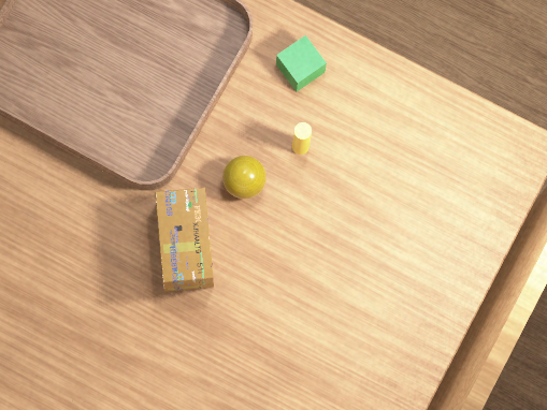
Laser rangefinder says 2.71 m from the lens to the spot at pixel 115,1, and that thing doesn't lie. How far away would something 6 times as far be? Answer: Going by the figure you gave, it's 16.26 m.
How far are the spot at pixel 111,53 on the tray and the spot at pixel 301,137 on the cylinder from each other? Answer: Straight line: 0.3 m.
